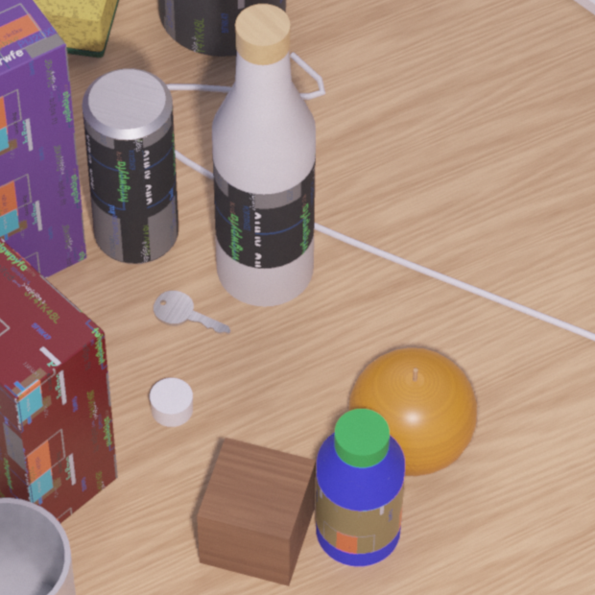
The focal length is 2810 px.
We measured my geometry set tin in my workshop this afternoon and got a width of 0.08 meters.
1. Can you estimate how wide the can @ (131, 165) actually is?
0.05 meters
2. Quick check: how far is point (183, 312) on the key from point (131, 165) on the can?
0.11 meters
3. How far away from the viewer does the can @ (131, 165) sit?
1.65 meters
